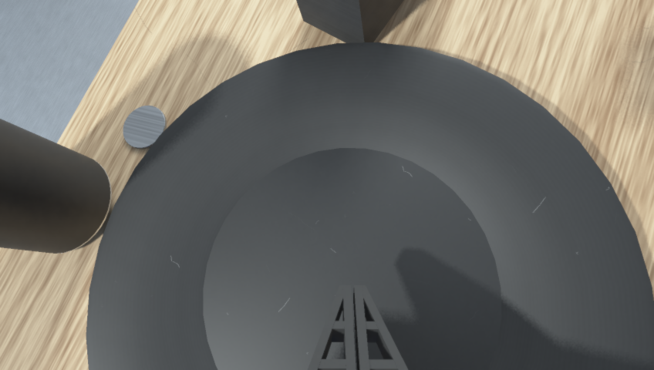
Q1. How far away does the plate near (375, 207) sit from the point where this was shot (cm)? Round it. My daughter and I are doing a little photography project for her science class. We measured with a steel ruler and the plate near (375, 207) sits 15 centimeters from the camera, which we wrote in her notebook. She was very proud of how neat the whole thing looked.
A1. 15

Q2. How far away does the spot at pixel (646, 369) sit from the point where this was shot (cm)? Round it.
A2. 11

